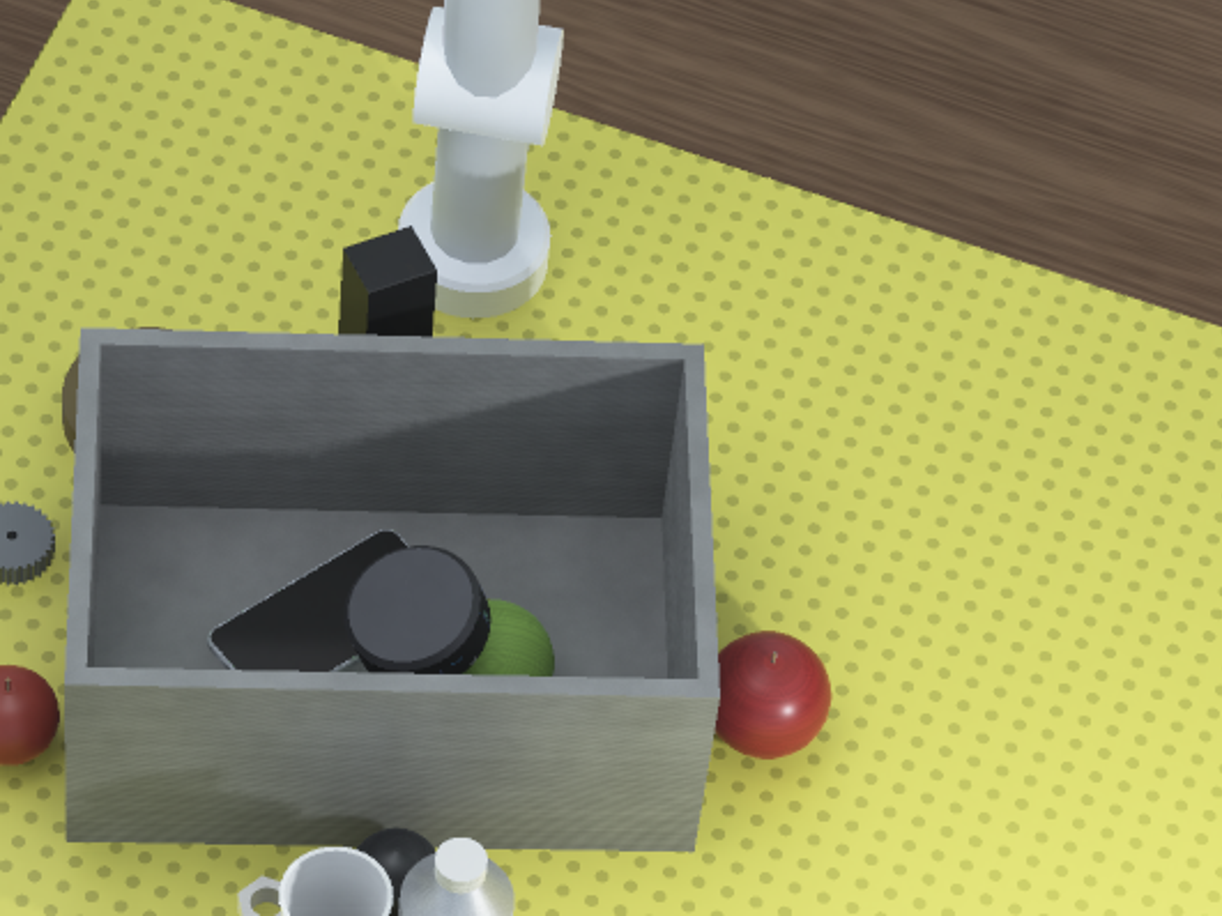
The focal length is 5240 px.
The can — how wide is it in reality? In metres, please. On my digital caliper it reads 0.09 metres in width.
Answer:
The stated value is 0.09 metres.
